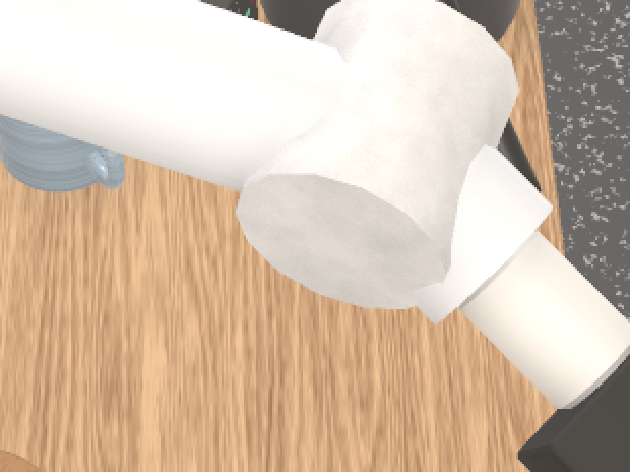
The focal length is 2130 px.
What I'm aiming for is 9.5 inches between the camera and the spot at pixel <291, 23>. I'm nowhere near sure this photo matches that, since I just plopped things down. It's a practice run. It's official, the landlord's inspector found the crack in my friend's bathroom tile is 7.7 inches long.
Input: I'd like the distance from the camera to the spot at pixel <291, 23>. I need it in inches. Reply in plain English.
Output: The spot at pixel <291, 23> is at a depth of 49.5 inches.
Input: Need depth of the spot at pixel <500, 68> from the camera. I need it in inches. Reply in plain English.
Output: The spot at pixel <500, 68> is at a depth of 36 inches.
